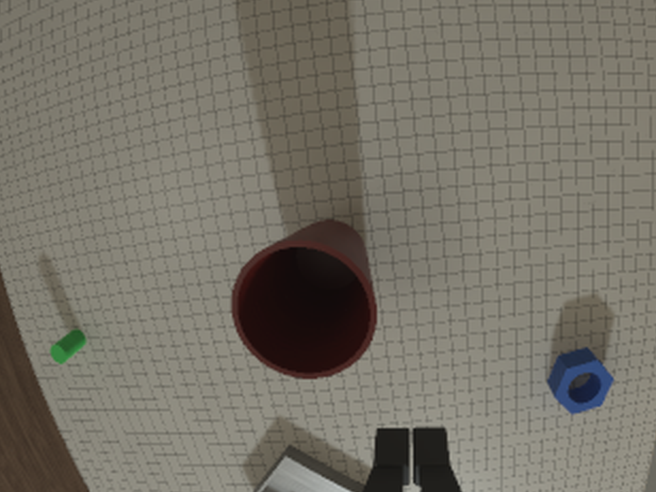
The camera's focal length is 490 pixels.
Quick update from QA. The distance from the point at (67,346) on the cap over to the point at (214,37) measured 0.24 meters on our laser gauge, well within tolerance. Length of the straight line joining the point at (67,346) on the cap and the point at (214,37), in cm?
Between the point at (67,346) on the cap and the point at (214,37), the distance is 24cm.
